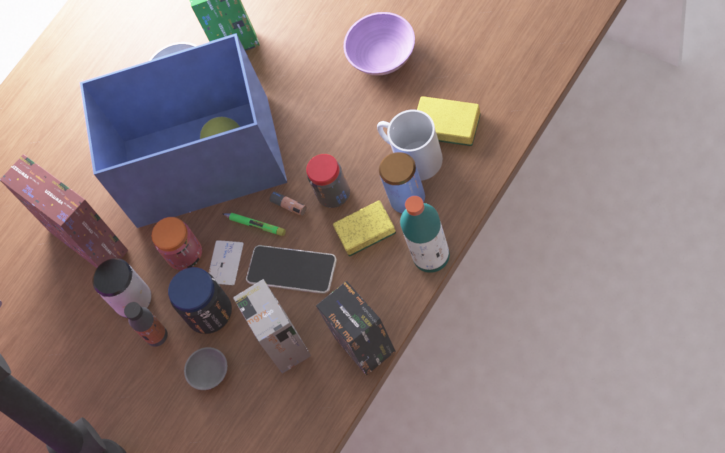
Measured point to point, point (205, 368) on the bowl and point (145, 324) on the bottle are 0.13 metres apart.
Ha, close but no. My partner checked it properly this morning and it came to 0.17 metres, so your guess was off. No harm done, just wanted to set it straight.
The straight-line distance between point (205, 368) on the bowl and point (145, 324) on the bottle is 0.17 metres.
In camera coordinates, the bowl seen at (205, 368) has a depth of 2.79 metres.
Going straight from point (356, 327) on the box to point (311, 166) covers 0.45 metres.
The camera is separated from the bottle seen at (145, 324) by 2.74 metres.
